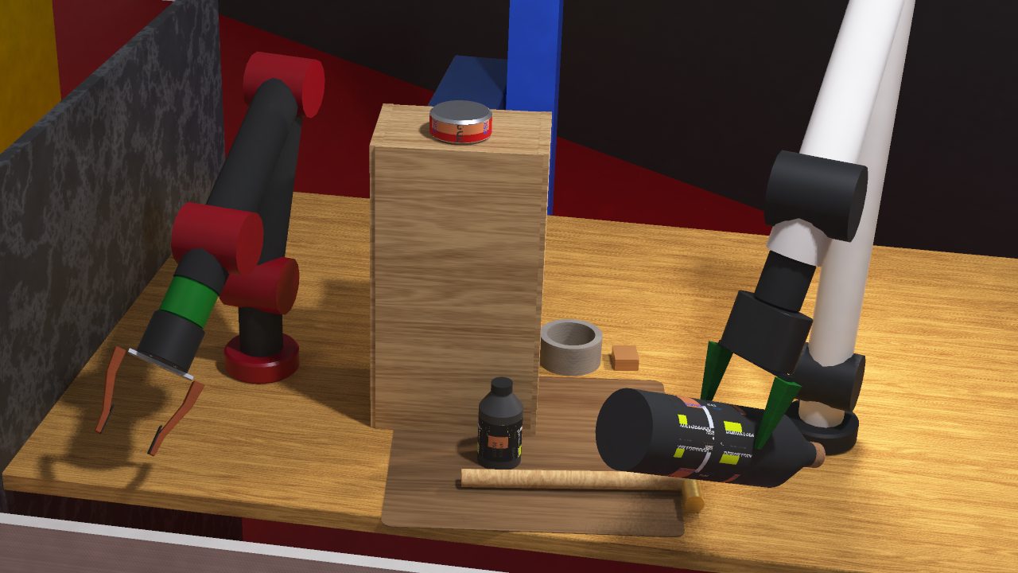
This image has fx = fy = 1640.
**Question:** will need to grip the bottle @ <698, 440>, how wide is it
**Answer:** 0.08 m

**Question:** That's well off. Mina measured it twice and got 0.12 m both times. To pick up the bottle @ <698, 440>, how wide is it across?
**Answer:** 0.12 m

